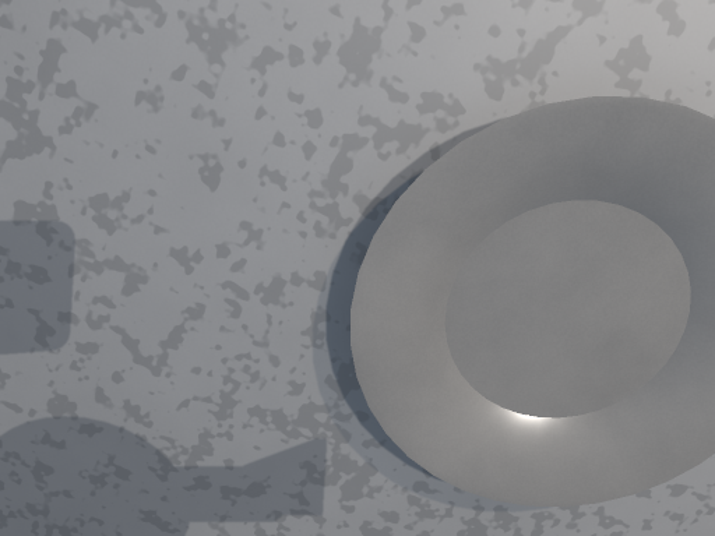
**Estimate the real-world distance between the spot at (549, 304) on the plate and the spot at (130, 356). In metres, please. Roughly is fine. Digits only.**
0.15

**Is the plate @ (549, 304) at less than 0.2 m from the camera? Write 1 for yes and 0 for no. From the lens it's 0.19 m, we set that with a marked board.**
1

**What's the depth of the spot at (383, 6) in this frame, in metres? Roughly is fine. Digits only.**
0.16

